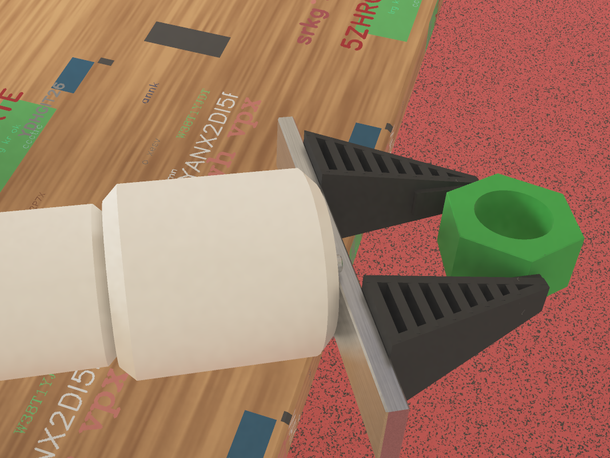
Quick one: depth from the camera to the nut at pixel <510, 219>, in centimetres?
26.4

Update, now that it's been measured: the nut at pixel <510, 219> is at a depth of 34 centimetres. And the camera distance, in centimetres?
34

